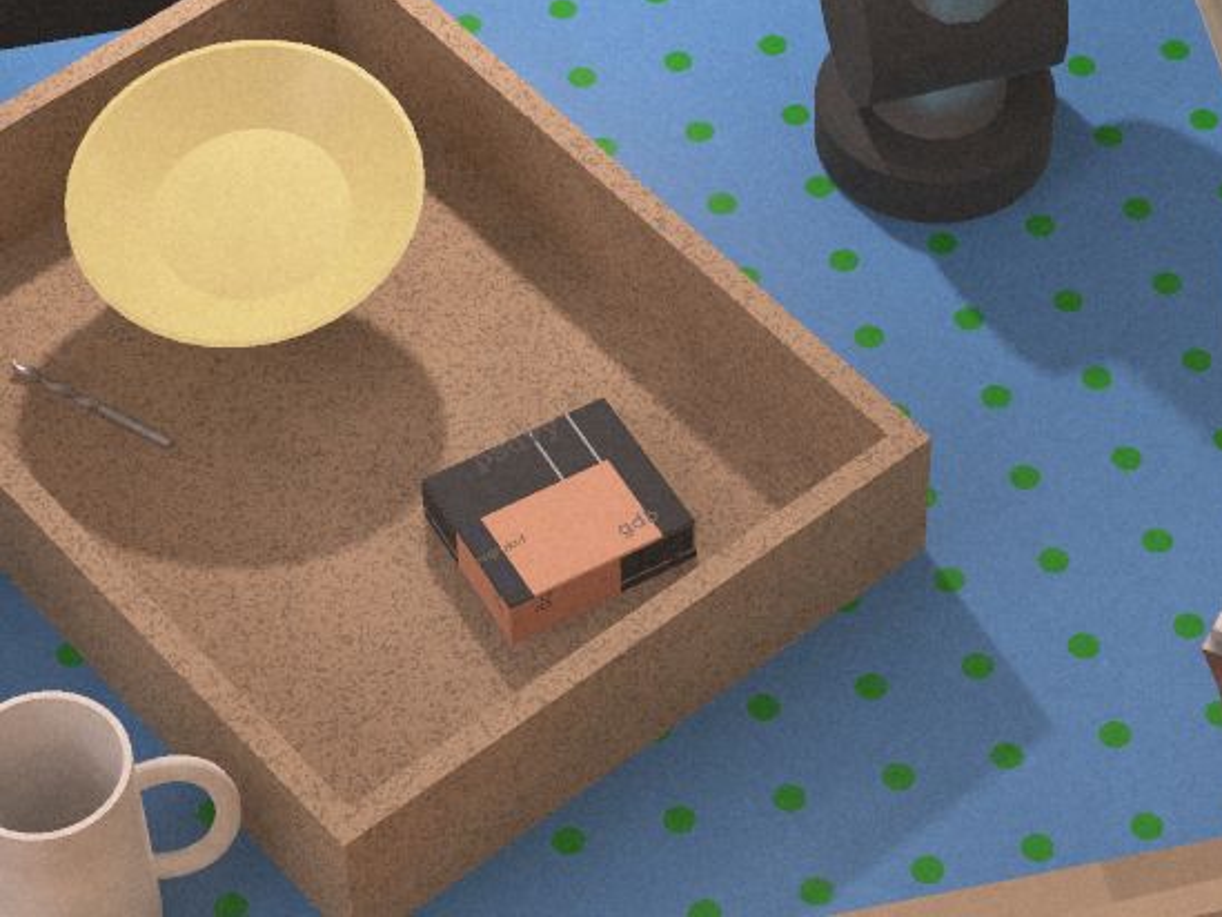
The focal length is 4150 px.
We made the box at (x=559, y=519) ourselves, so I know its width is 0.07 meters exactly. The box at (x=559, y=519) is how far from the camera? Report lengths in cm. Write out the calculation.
True size = 7.0 cm, as given
Opposite edges: (458, 565), (658, 471)
Apparent size = sqrt((658 - 458)^2 + (565 - 471)^2) = 221 px
Depth = focal length * true size / apparent size = 4150 * 7.0 / 221 = 131.4 cm
